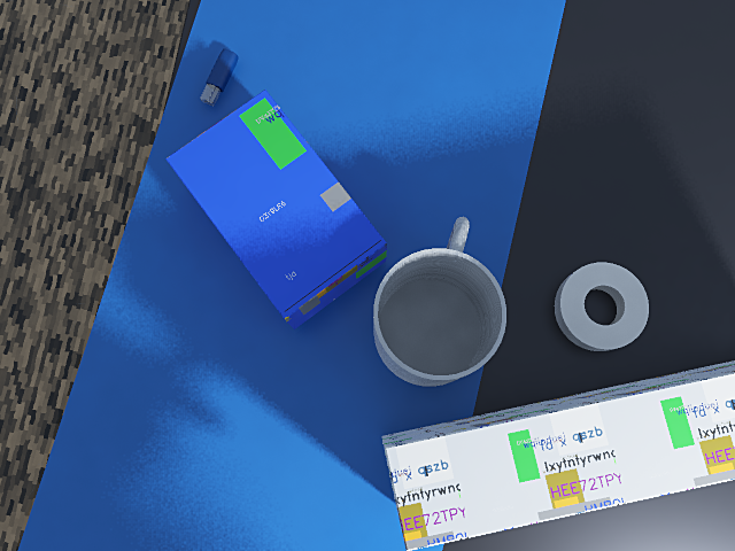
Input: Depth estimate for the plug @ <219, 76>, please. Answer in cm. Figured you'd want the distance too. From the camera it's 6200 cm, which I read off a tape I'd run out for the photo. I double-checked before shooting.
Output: 6200 cm can't be right. It looks like about 60.4 cm.
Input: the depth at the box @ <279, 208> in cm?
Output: ~52.8 cm
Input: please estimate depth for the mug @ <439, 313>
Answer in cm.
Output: ~57.1 cm
